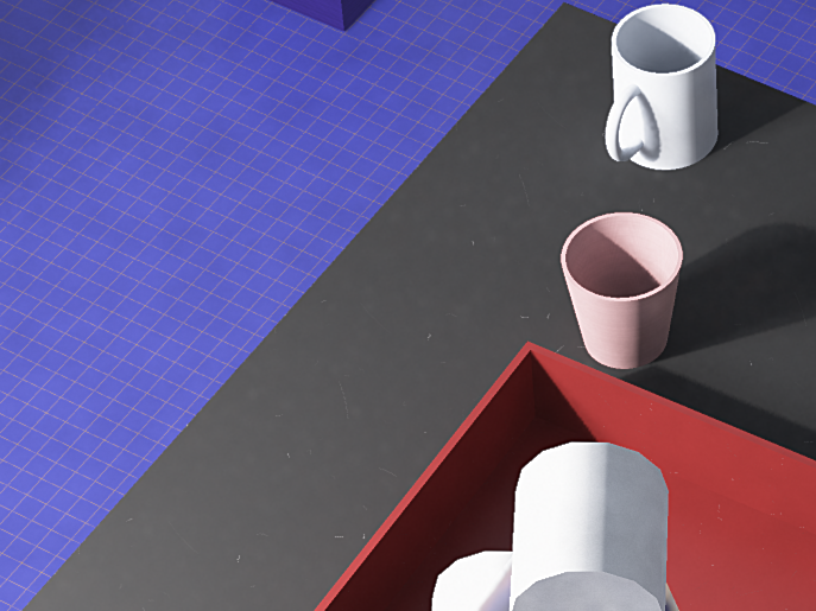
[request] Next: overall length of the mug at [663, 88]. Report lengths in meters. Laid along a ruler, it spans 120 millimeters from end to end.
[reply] 0.12
